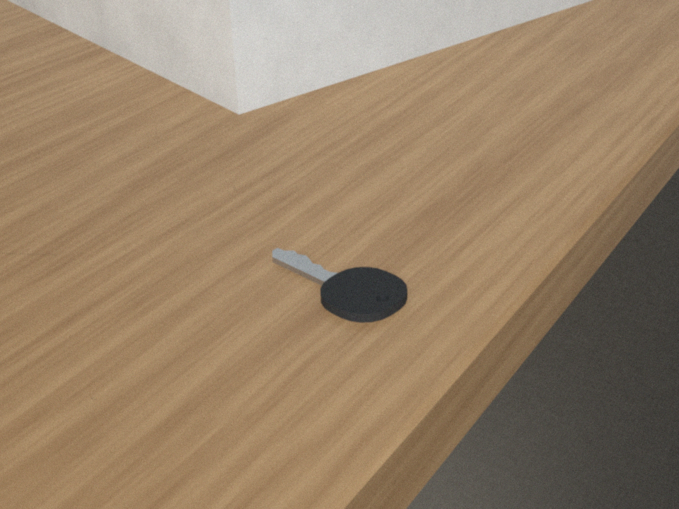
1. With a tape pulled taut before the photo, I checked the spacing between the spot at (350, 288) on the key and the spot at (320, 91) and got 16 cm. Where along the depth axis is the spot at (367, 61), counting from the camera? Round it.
43 cm.
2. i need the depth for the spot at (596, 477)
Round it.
112 cm.
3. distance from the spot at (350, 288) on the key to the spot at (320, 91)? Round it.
16 cm.
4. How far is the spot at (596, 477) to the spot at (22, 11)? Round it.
84 cm.
